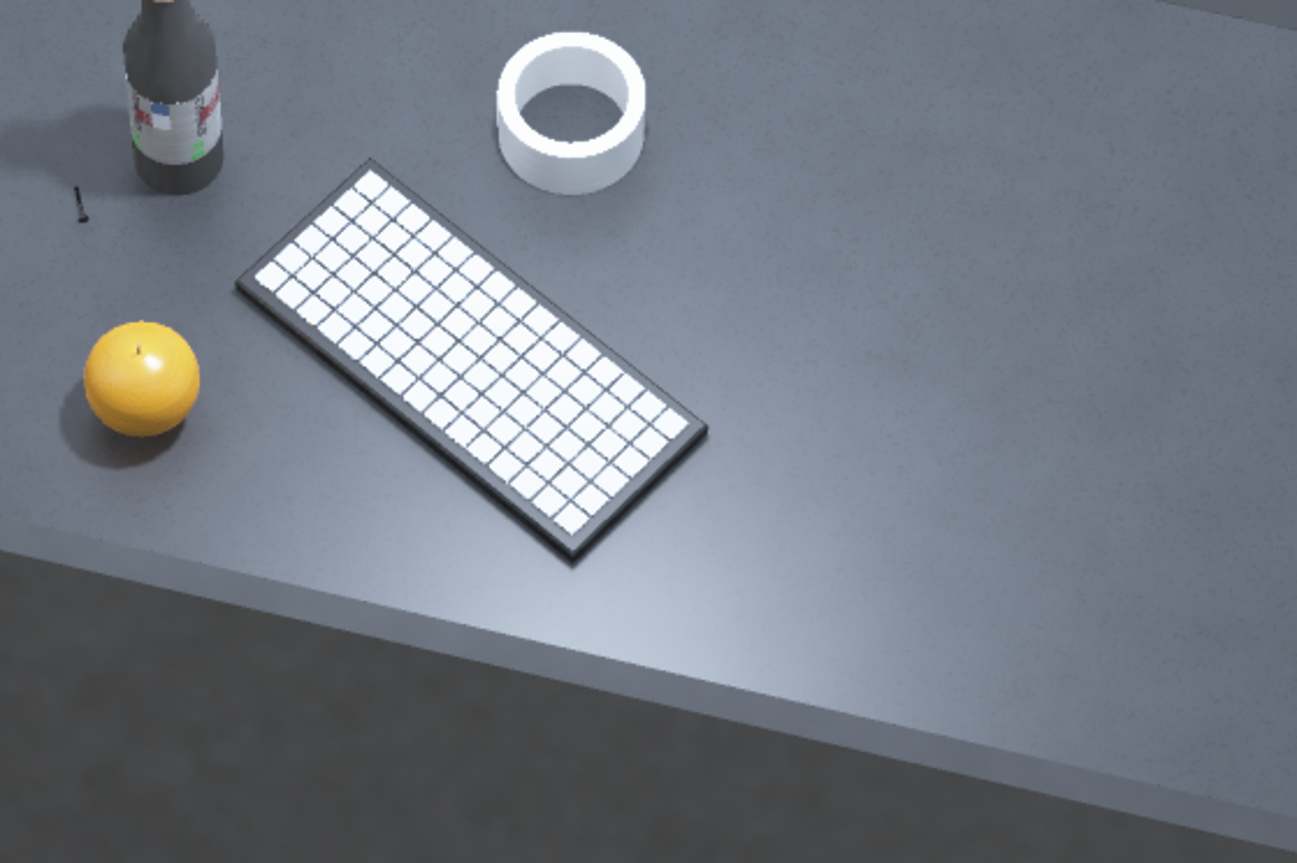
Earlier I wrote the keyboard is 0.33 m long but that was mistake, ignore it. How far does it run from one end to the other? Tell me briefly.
0.3 m or so.
